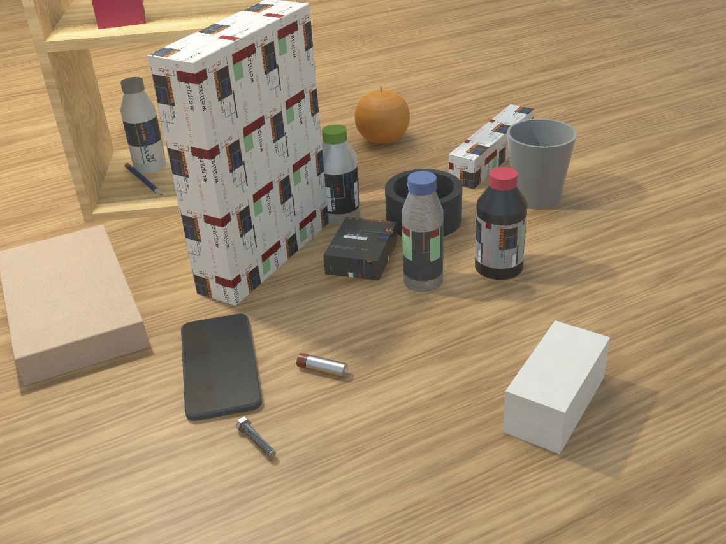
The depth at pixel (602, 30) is 160.3 centimetres.
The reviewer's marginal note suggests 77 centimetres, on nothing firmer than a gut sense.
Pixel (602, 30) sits 160.3 centimetres from the camera.
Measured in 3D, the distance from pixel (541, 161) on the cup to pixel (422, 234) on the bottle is 22.3 centimetres.
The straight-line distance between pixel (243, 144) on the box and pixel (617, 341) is 43 centimetres.
